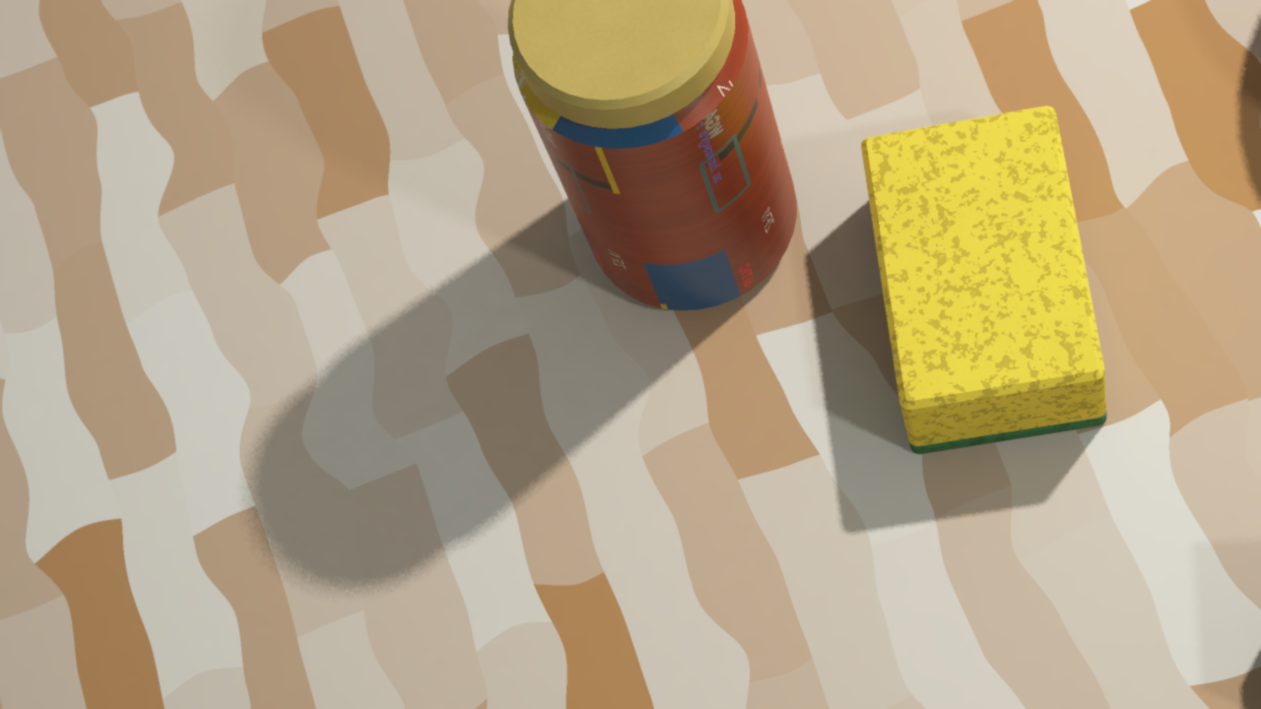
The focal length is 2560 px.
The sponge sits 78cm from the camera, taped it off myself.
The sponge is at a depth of 78cm.
